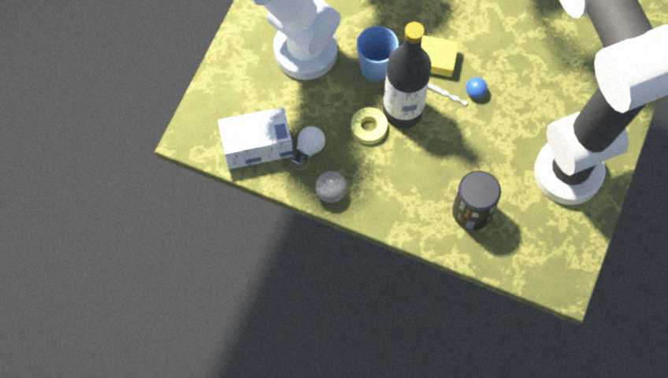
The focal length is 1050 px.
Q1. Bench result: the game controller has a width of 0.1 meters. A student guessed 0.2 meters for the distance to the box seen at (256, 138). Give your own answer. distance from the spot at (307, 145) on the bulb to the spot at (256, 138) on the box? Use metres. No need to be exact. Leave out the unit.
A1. 0.1

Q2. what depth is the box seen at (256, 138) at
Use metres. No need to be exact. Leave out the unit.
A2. 1.9

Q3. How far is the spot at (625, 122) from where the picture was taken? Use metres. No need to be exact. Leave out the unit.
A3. 1.6

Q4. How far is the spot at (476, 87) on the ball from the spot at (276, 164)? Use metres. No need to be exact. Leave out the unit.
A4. 0.4

